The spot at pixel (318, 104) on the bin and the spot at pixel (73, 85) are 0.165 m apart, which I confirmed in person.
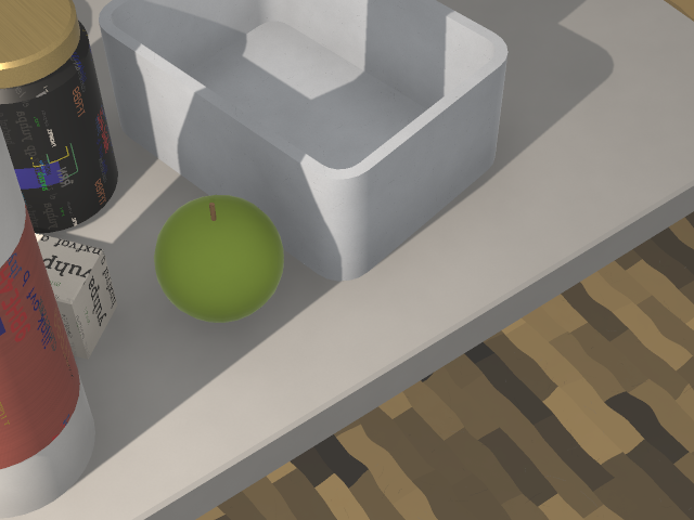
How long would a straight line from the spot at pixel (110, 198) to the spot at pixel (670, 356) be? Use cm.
96.4 cm.
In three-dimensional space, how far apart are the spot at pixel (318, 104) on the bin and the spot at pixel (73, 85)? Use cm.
16.5 cm.
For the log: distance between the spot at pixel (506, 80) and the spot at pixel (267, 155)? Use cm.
19.2 cm.
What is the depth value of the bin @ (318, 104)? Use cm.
68.9 cm.
